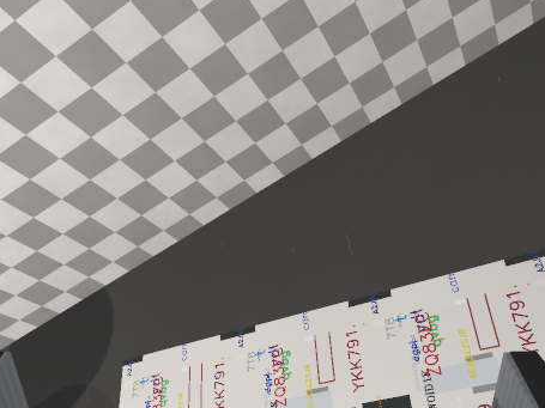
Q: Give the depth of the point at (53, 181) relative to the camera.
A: Roughly 67.3 cm
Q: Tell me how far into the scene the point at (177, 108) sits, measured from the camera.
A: Roughly 64.5 cm
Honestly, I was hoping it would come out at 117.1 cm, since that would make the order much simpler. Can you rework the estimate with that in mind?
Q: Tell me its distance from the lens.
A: Roughly 64.5 cm
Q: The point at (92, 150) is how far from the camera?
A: Roughly 65.5 cm
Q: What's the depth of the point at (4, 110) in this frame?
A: Roughly 58.8 cm
